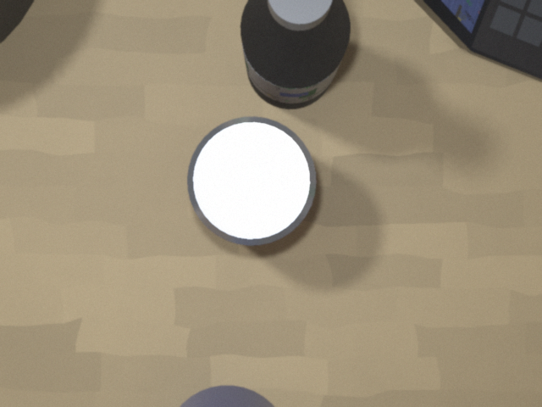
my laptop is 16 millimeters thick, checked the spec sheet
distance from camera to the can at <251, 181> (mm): 578
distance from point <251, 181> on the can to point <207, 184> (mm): 25
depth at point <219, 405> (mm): 614
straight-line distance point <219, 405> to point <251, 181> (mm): 141
